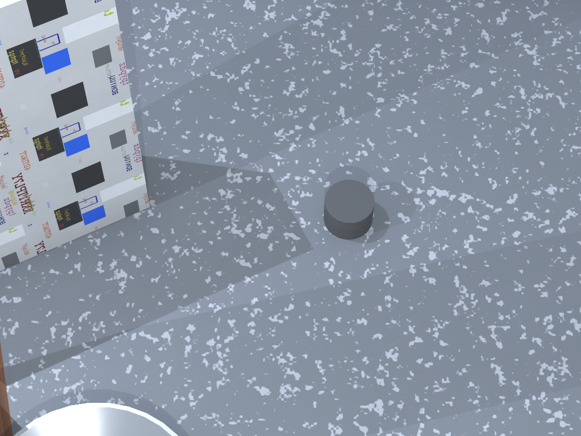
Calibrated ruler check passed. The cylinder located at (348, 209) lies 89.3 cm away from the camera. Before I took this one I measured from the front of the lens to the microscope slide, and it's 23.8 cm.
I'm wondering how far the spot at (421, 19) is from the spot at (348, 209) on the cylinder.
18.2 cm

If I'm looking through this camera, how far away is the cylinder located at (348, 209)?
89.3 cm

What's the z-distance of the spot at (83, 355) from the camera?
86.7 cm

